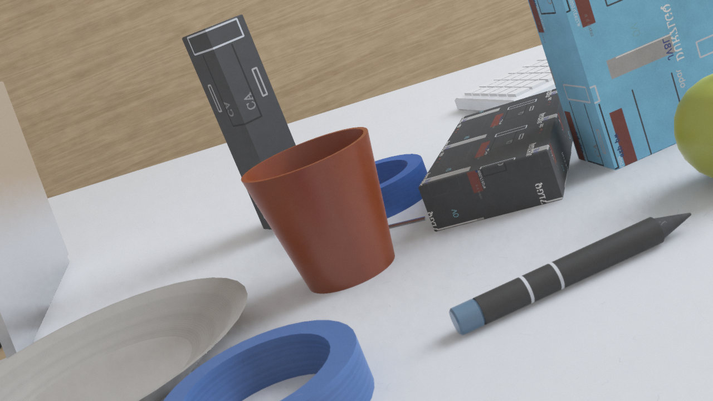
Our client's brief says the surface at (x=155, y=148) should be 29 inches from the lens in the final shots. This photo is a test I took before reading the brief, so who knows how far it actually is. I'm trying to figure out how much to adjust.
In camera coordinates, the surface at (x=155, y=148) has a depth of 134 inches.
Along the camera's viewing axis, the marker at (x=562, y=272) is 17 inches out.
